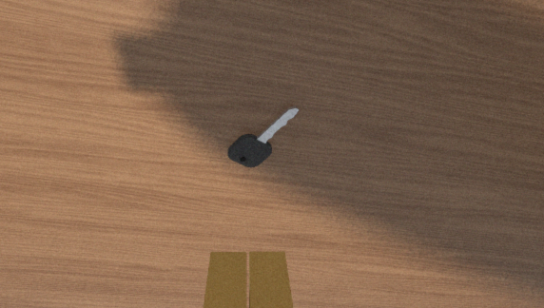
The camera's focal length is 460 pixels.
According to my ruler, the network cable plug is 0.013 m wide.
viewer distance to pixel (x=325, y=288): 0.386 m
